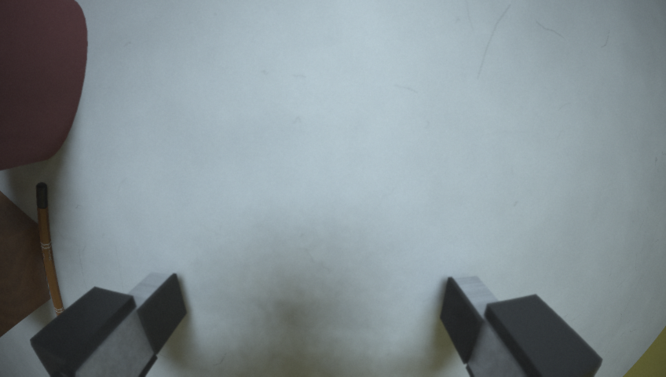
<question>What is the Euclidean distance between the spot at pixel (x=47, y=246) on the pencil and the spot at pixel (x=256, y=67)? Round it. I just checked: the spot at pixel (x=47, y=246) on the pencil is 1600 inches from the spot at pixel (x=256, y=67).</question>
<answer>I think there's been a mix-up: it looks like 6 inches, not 1600 inches.</answer>
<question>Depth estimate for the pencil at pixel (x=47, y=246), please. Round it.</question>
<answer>Looks like 4 inches.</answer>
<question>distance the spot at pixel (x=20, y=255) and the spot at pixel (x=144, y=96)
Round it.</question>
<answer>5 inches or so.</answer>
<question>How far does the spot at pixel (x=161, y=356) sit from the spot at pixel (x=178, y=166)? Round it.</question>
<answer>It comes to 4 inches.</answer>
